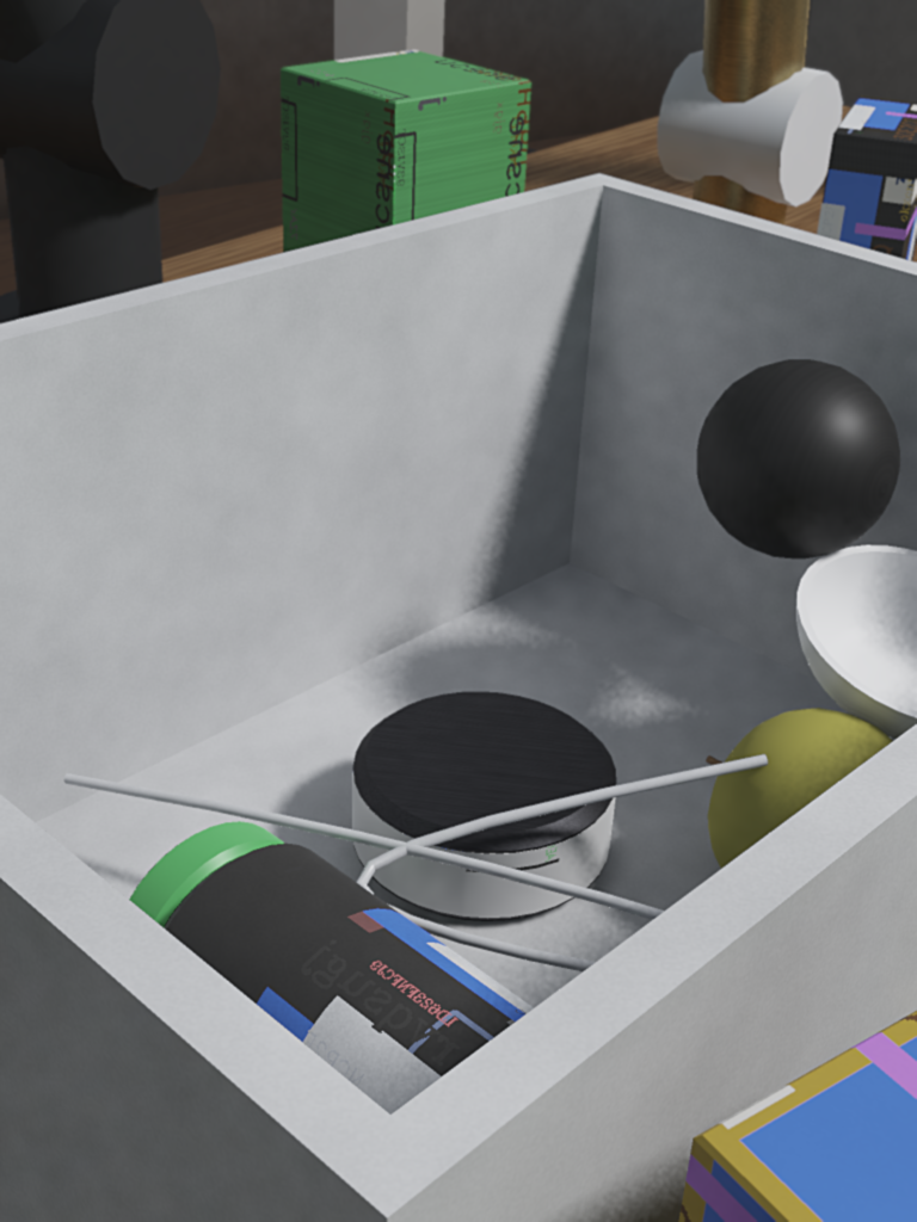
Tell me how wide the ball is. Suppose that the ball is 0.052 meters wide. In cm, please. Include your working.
True size = 5.2 cm (from the question)
So the width is 5.2 cm.
